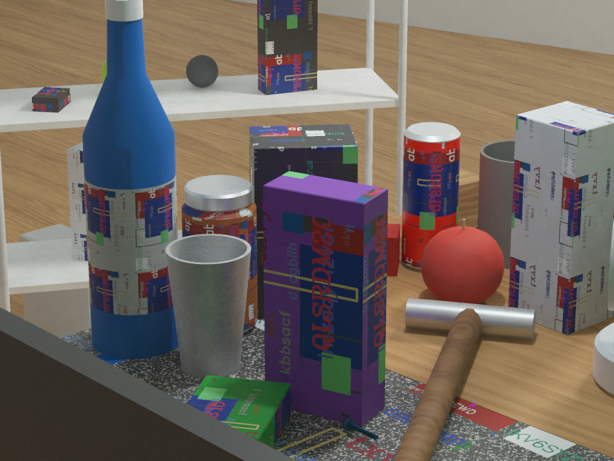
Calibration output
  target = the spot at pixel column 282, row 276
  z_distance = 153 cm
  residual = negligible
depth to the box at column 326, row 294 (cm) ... 151.3
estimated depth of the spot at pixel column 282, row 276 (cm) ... 153
